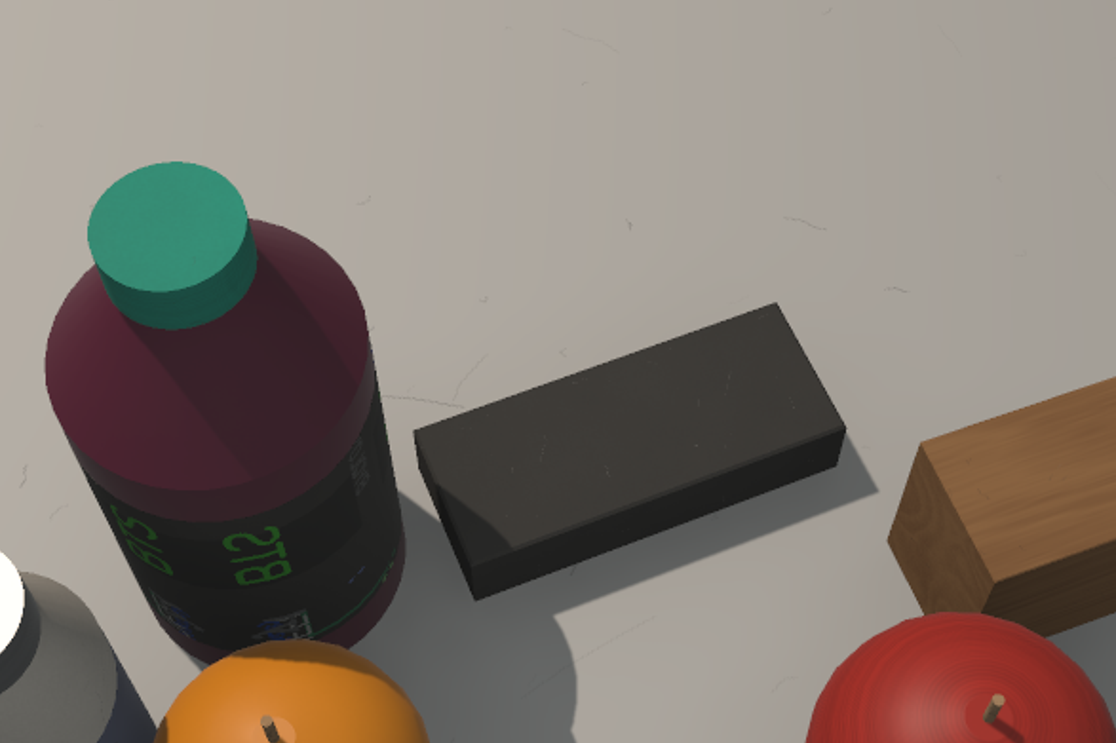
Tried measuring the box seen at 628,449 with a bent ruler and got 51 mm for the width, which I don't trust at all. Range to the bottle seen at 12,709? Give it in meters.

0.359

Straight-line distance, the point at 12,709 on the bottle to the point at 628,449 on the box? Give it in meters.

0.168

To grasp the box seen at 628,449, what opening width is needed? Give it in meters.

0.045

